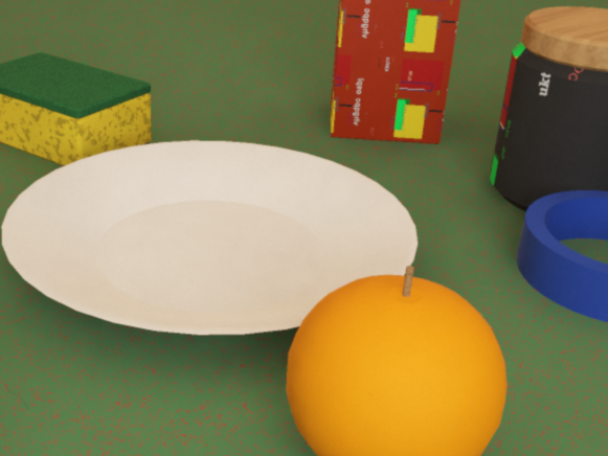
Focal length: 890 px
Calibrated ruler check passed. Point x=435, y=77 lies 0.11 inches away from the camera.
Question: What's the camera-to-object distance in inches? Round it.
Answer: 0.11 inches can't be right. It looks like about 22 inches.

